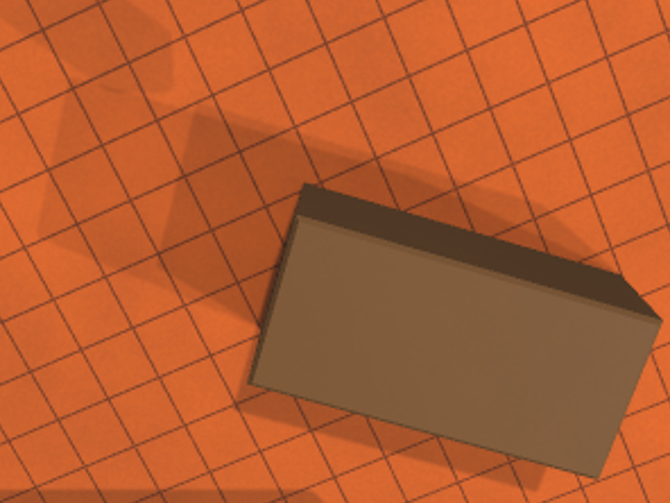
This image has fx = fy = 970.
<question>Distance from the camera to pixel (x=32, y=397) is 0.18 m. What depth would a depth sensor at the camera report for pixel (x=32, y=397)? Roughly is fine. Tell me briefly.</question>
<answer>0.18 m from the camera.</answer>
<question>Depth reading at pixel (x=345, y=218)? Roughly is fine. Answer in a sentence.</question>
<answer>The camera is 0.15 m from pixel (x=345, y=218).</answer>
